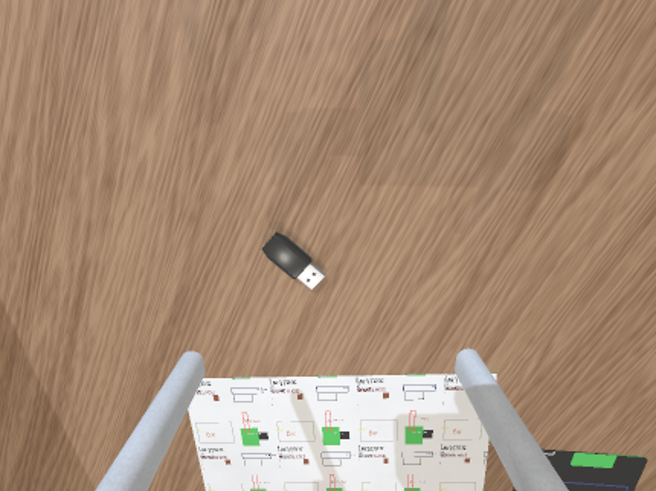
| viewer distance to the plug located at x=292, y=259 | 0.211 m. |
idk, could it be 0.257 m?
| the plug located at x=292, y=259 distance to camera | 0.211 m. |
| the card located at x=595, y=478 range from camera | 0.26 m. |
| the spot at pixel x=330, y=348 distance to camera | 0.237 m. |
